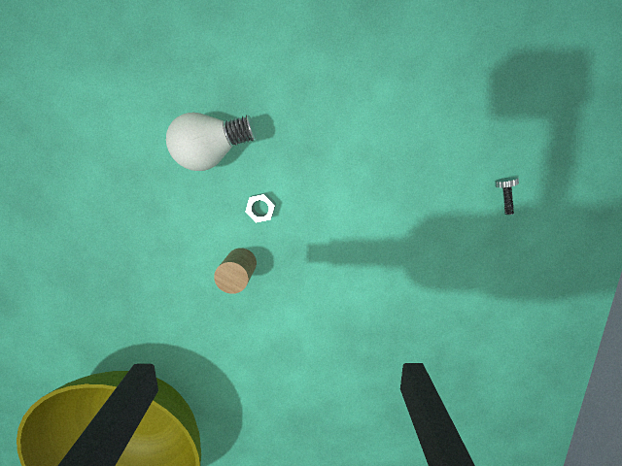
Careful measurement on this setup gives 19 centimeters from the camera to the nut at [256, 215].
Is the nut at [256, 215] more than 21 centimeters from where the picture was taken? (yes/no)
No
